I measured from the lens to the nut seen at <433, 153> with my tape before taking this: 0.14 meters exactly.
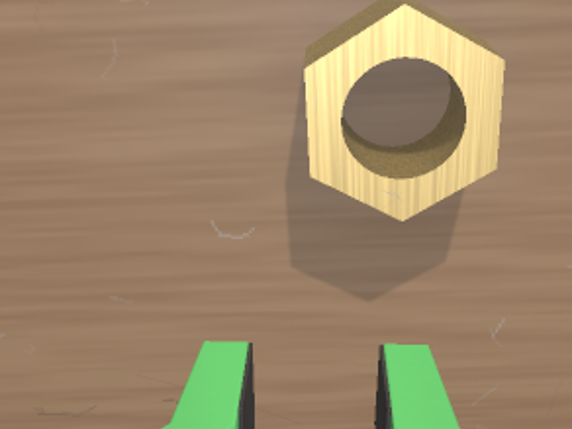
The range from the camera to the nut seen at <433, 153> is 0.14 meters.
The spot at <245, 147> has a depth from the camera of 0.153 meters.
